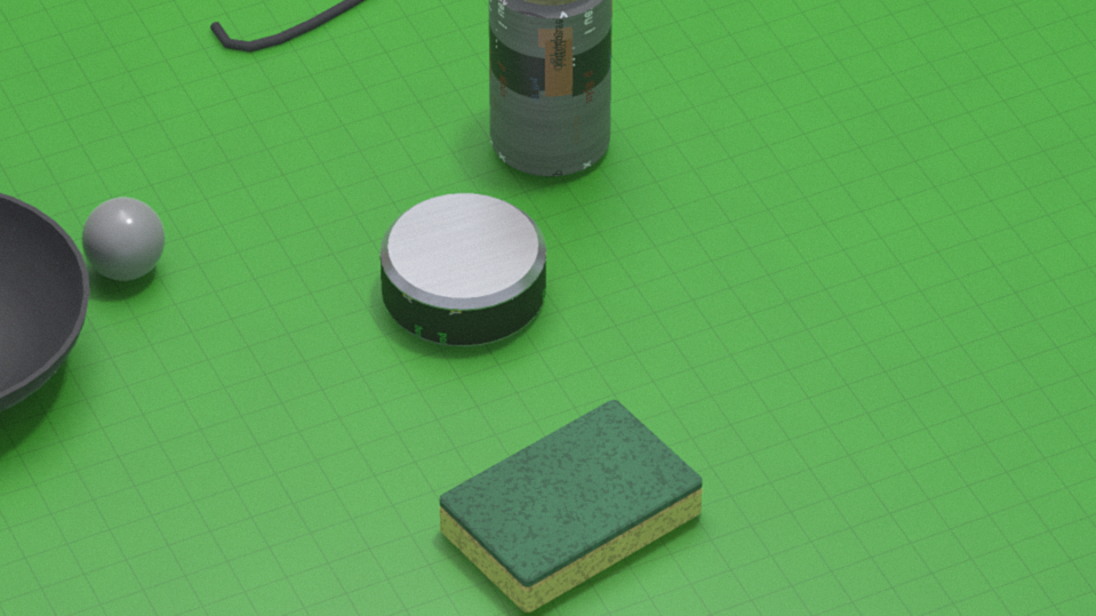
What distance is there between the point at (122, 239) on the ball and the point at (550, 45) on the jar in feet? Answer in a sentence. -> The direct distance between the point at (122, 239) on the ball and the point at (550, 45) on the jar works out to 0.8ft.
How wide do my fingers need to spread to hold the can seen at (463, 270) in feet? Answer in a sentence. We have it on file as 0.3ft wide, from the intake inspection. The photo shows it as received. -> Width-wise, the can seen at (463, 270) comes in at 0.3ft.
